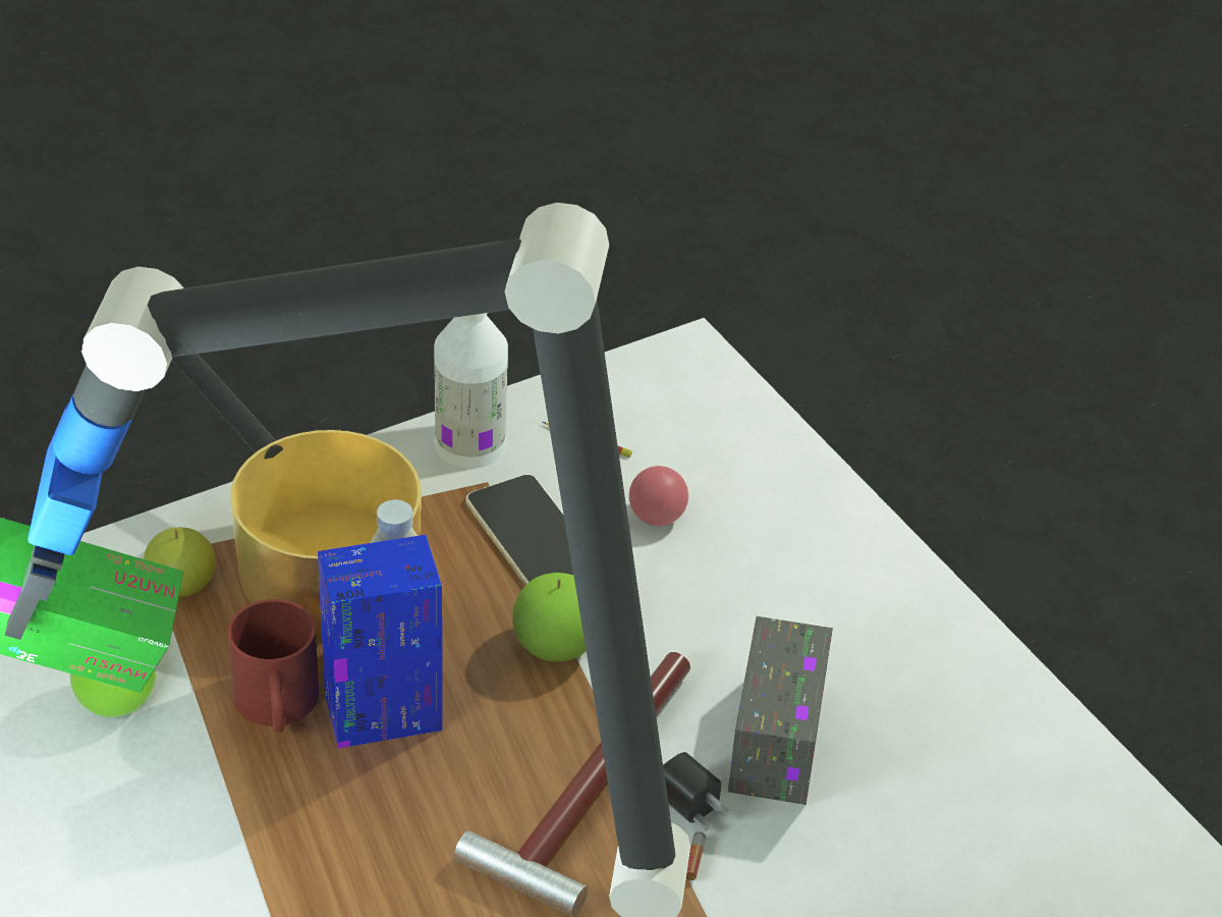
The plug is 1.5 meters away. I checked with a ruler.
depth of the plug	1.5 meters
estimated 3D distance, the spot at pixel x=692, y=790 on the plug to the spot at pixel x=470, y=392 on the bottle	0.36 meters
